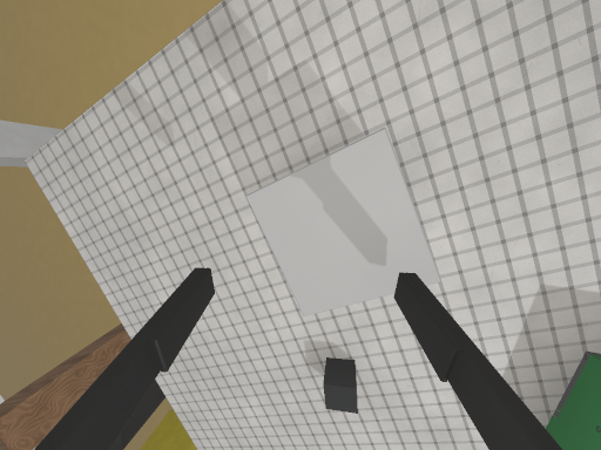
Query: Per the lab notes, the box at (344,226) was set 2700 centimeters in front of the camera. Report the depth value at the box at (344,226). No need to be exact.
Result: About 11 centimeters, going by the photo. Is 2700 centimeters a typo?
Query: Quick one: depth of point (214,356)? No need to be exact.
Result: 24 centimeters
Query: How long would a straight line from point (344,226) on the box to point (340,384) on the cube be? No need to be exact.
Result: 15 centimeters
